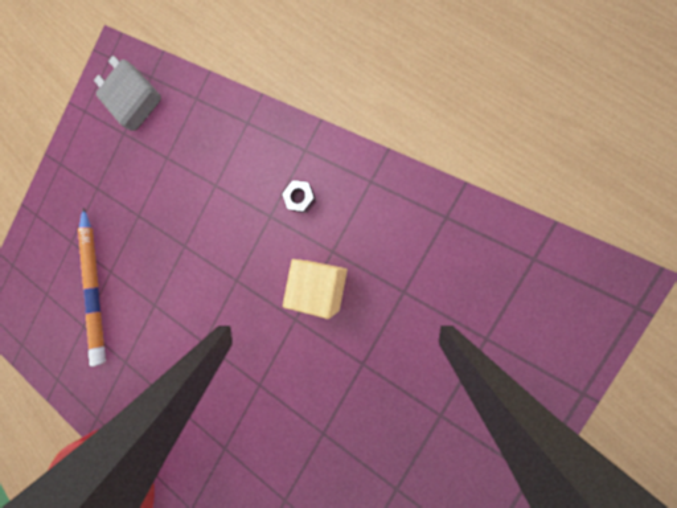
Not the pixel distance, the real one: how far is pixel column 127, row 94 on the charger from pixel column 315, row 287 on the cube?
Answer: 0.233 m
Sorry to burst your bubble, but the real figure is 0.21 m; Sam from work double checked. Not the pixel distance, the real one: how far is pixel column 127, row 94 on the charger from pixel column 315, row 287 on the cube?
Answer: 0.21 m
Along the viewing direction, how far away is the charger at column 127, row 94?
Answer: 0.19 m
